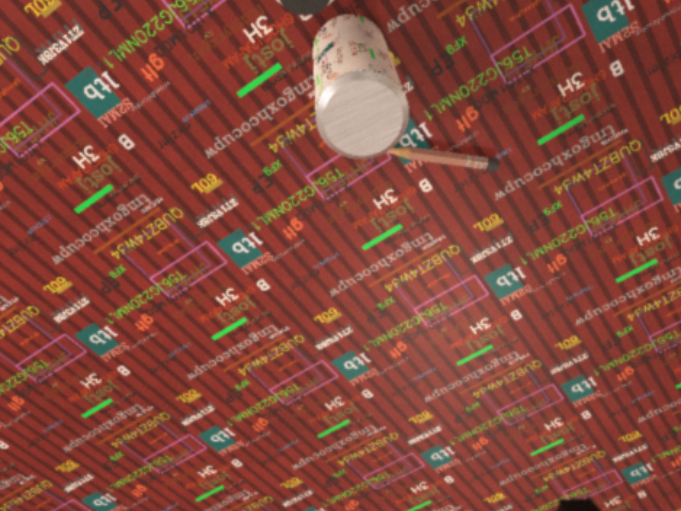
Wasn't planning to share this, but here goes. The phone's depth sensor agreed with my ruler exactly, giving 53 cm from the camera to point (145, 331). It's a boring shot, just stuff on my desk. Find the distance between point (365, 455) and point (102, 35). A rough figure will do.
42 cm
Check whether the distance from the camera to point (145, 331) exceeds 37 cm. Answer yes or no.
yes
